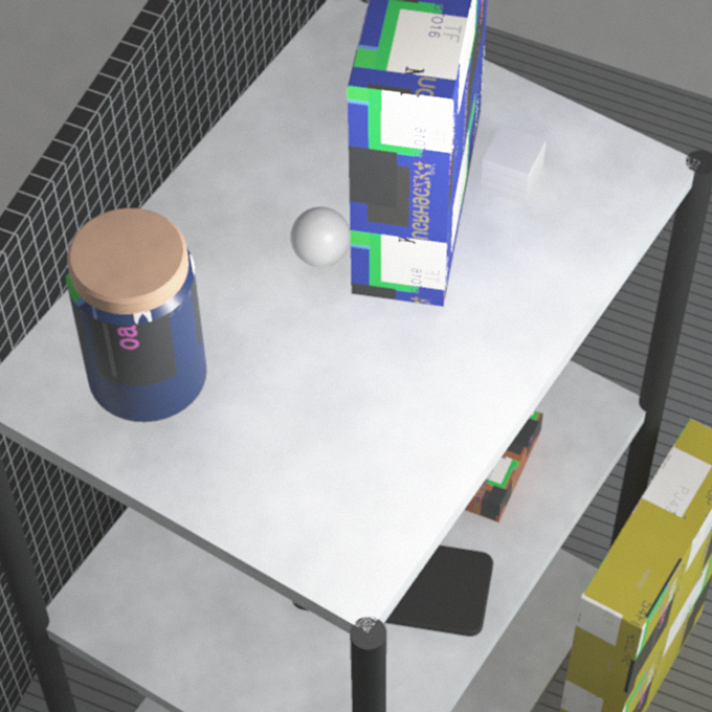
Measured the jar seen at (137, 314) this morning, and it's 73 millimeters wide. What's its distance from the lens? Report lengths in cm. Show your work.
Actual size ≈ 7.3 cm (your figure)
Opposite edges: (76, 327), (198, 302)
Size in the image = √((198 − 76)² + (327 − 302)²) = 125 px
Focal length ≈ 2030 px
Distance = focal length × actual size / size in the image = 2030 × 7.3 / 125 = 118.6 cm
